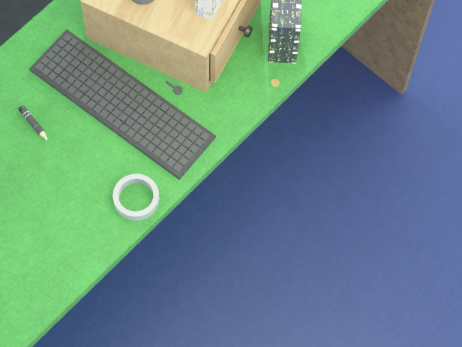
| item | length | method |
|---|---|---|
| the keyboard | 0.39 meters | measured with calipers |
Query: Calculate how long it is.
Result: 0.39 meters.
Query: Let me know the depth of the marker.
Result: 2.53 meters.
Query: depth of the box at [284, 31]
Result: 2.49 meters.
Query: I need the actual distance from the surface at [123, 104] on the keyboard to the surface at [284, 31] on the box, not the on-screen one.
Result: 0.35 meters.
